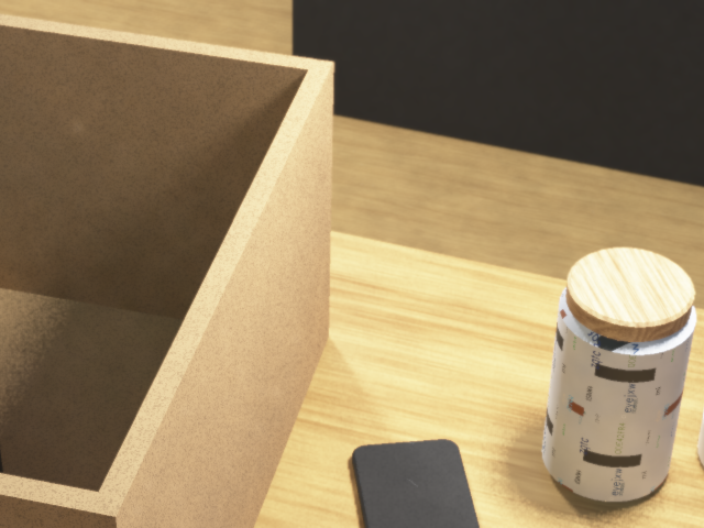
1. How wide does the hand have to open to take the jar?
About 78mm.
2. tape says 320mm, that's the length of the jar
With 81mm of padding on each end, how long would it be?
Going by the figure you gave, it's 482mm.
